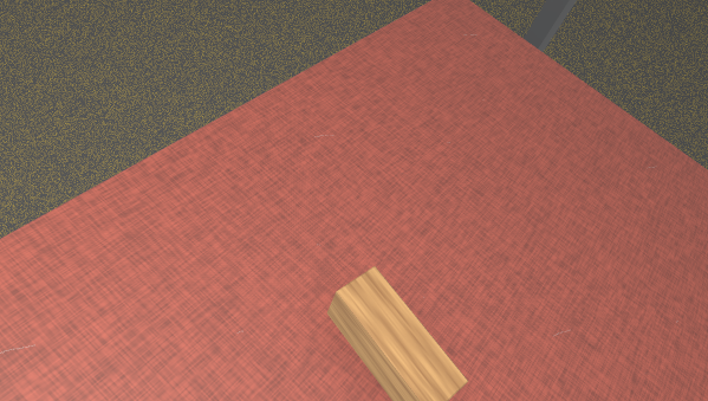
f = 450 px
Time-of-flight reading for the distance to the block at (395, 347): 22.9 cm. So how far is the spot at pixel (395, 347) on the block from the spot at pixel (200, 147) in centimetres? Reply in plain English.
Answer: The distance from the spot at pixel (395, 347) on the block to the spot at pixel (200, 147) is 18.7 cm.
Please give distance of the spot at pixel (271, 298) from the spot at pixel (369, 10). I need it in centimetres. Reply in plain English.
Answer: Straight-line distance, the spot at pixel (271, 298) to the spot at pixel (369, 10): 132.8 cm.
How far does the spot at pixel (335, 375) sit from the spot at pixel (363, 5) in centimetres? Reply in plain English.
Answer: Straight-line distance, the spot at pixel (363, 5) to the spot at pixel (335, 375): 137.4 cm.
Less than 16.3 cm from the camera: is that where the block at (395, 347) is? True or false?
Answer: False.
